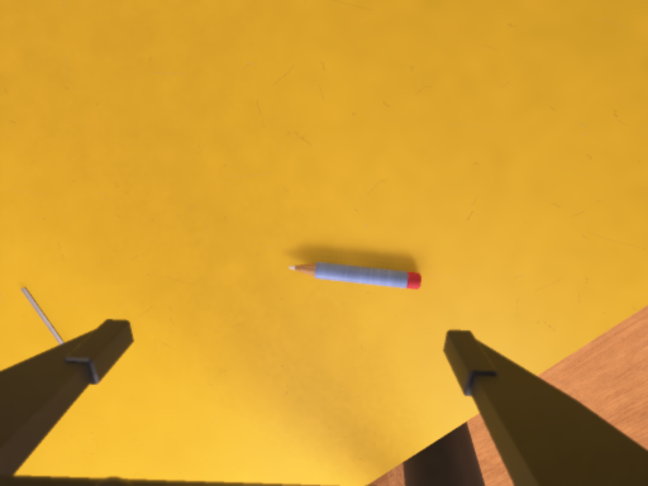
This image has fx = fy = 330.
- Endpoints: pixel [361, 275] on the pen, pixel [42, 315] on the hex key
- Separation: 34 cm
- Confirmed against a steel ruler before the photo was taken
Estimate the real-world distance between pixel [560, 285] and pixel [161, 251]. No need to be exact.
34 cm.

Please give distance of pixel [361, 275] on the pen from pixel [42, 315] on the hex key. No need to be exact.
34 cm.

